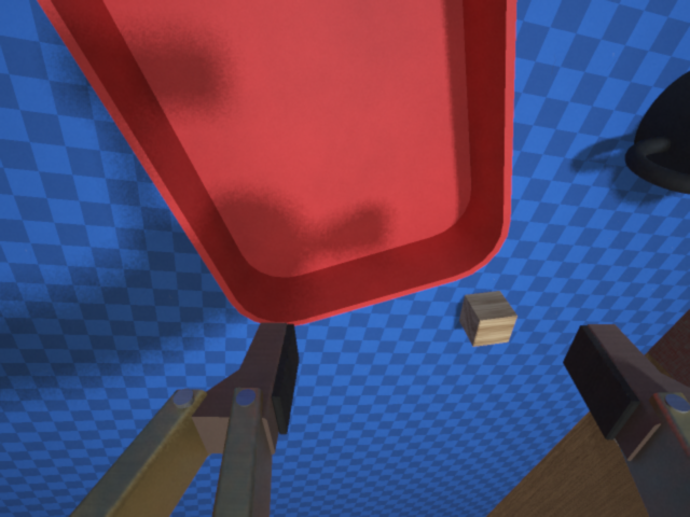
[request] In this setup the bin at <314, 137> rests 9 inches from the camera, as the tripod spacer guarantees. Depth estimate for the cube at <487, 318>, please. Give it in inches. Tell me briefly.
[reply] It's 12 inches away.
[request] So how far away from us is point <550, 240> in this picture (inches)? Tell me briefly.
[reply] 12 inches from the camera.
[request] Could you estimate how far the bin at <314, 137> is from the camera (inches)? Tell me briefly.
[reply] 9 inches.
